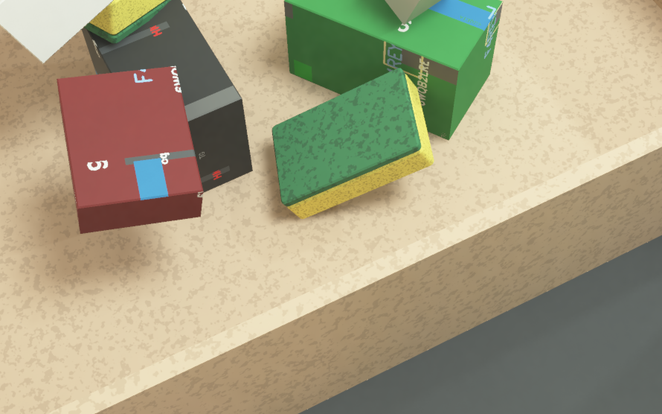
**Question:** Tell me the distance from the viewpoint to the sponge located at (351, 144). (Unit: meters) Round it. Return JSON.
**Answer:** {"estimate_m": 0.63}

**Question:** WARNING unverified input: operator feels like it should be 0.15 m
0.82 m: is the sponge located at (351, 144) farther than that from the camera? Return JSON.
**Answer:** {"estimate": false}

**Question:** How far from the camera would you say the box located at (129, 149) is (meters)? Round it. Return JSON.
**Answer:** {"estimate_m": 0.55}

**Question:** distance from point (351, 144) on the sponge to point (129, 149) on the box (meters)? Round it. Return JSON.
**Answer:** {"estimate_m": 0.14}

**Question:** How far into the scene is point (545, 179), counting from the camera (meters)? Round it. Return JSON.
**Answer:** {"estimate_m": 0.67}

